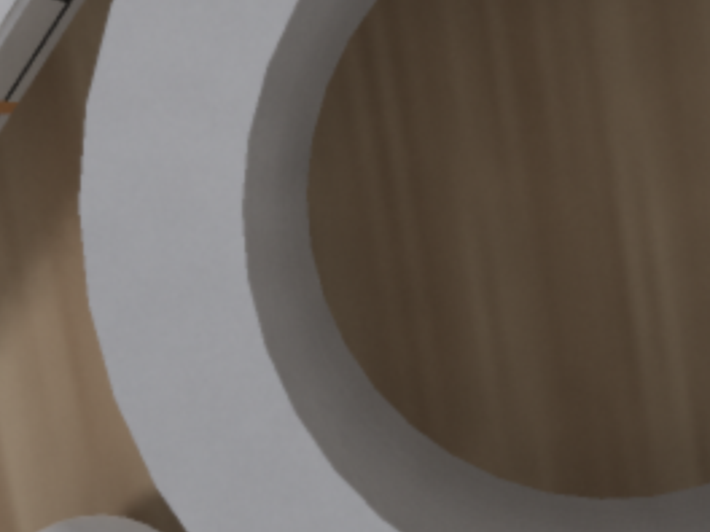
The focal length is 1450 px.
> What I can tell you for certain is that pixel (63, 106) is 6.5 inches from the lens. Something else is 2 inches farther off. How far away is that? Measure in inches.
8.5 inches
